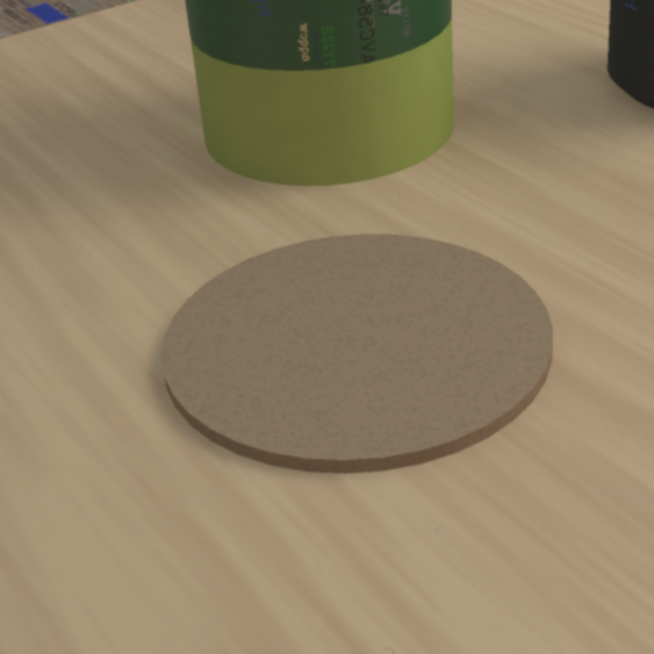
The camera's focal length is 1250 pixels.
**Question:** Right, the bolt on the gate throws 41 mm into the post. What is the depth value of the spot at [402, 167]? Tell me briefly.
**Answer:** 405 mm, roughly.

